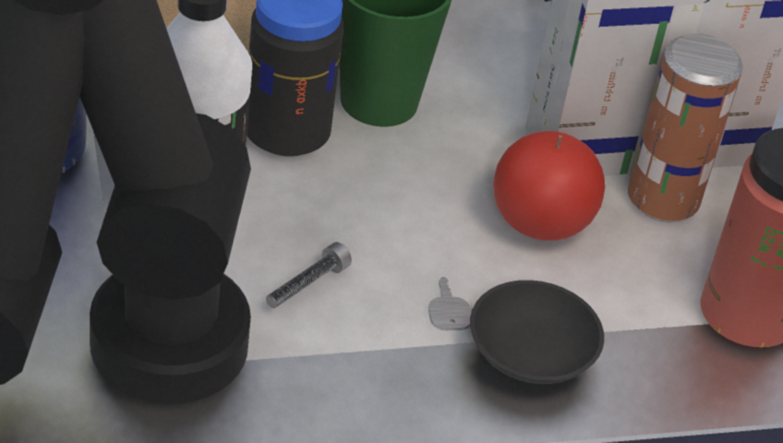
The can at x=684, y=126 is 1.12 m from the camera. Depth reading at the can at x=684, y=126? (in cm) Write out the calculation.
Distance from the camera = 112.0 cm (from the question)
No estimate is needed, so the answer is 112.0 cm.
